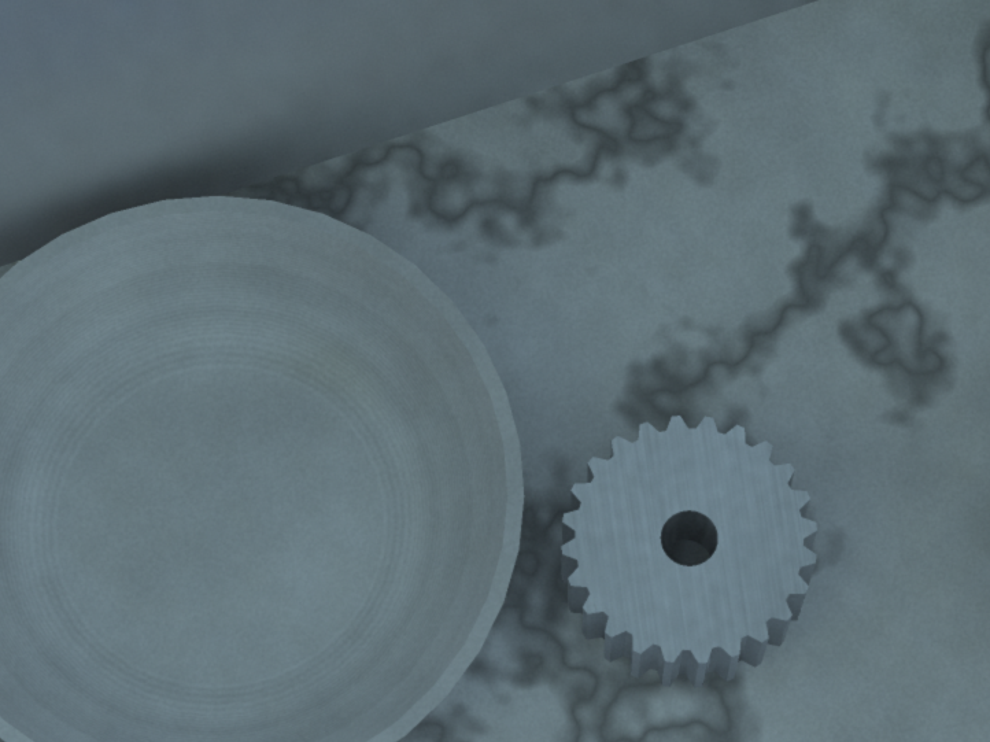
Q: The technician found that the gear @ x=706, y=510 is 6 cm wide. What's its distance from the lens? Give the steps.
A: Actual size = 6.0 cm, as given
Opposite edges: (562, 551), (812, 551)
Size in the image = 812 − 562 = 250 px
Focal length ≈ 3180 px
Depth = focal length × actual size ÷ size in the image = 3180 × 6.0 ÷ 250 = 76.3 cm
